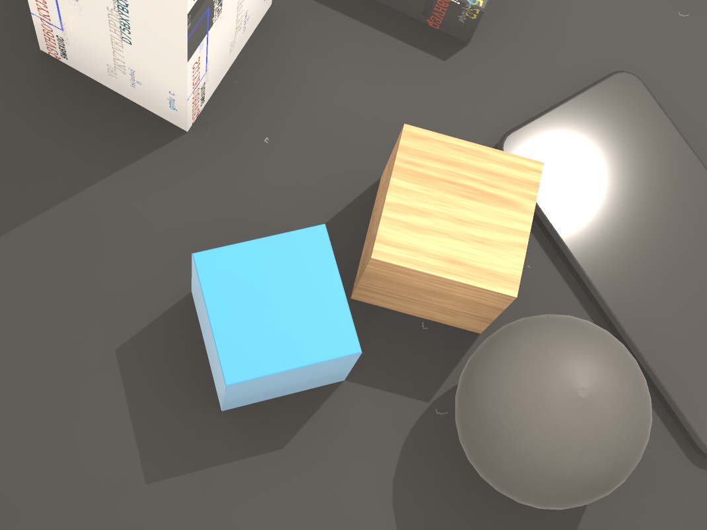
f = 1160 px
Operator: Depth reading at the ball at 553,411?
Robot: Along the camera's viewing axis, the ball at 553,411 is 0.367 m out.
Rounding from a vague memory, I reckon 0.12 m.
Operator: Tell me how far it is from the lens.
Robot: The distance from the camera to the ball at 553,411 is 0.367 m.
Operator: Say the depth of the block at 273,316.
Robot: The block at 273,316 has a depth from the camera of 0.383 m.
